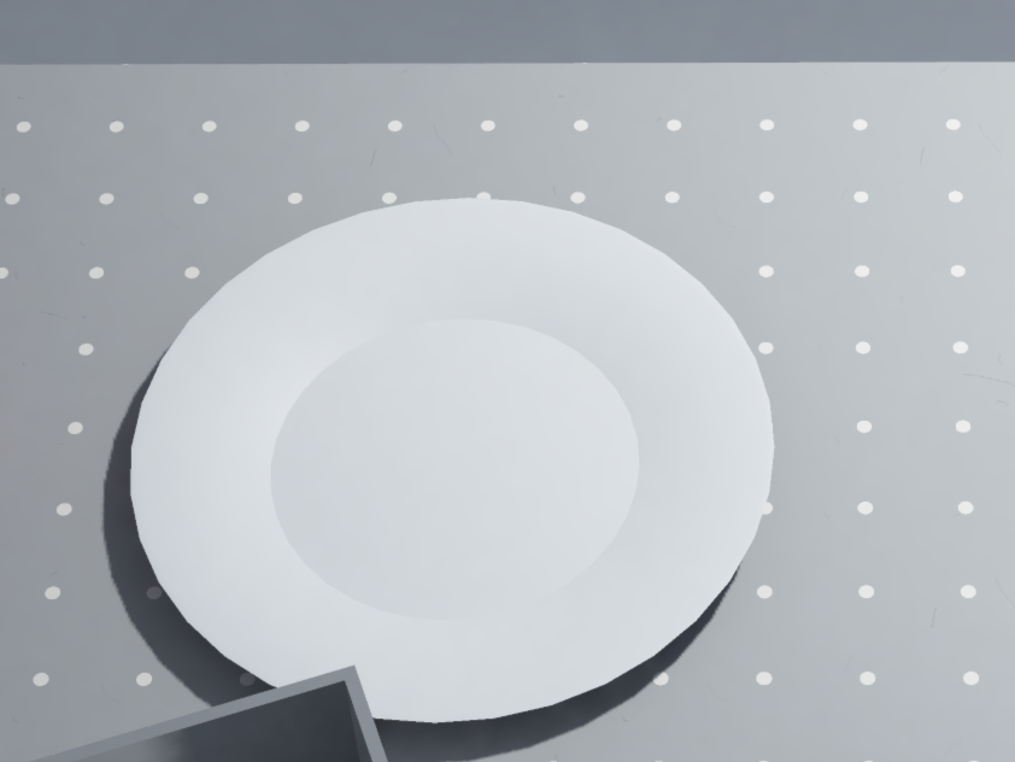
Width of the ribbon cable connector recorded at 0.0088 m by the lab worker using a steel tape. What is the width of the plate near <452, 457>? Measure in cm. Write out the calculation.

Depth ≈ 155.8 cm
Edge pixels: (132, 484), (771, 435)
Size in the image = √((771 - 132)² + (484 - 435)²) = 641 px
Focal length ≈ 3810 px
Physical size = depth × size in the image / focal length = 155.8 × 641 / 3810 = 26.2 cm
